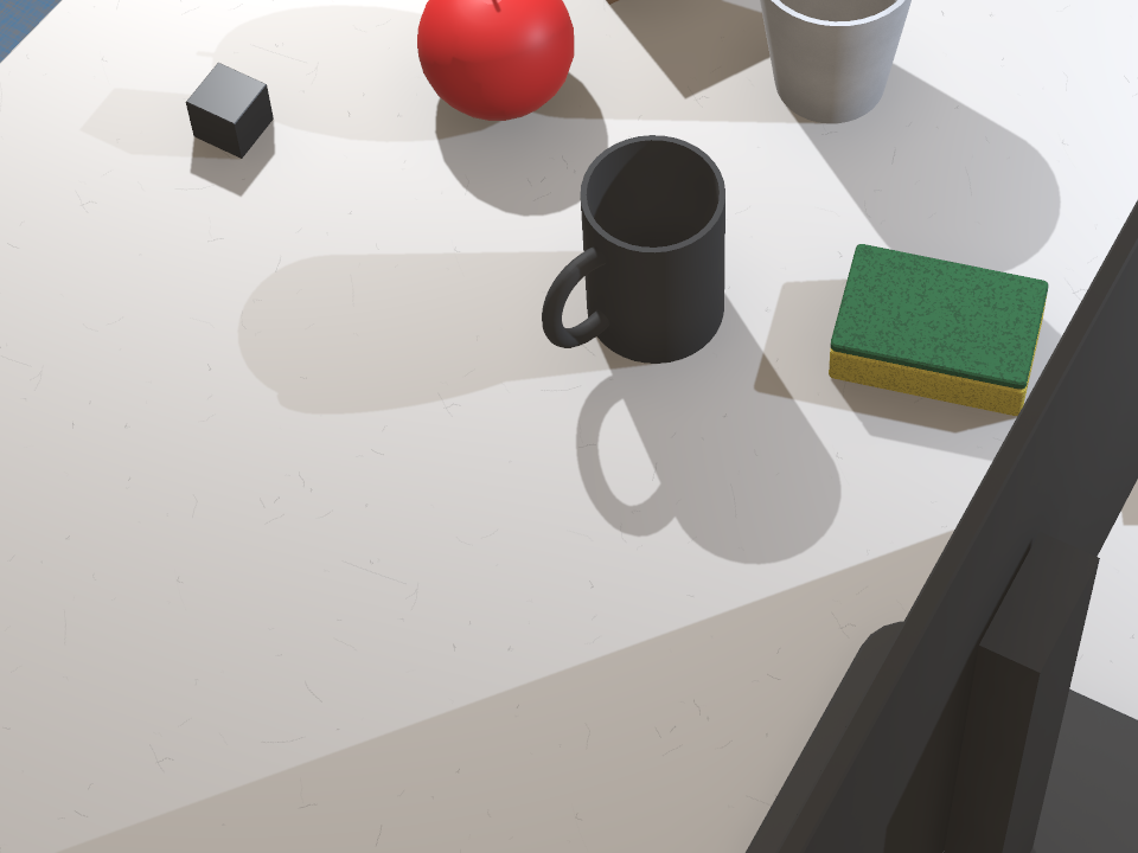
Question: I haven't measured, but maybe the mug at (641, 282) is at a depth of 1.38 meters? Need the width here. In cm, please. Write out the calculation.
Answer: Distance from the camera ≈ 144.7 cm
Endpoints: (583, 236), (723, 262)
Apparent span = √((723 - 583)² + (262 - 236)²) = 142 px
Focal length ≈ 2970 px
Actual span = distance from the camera × apparent span / focal length = 144.7 × 142 / 2970 = 6.9 cm
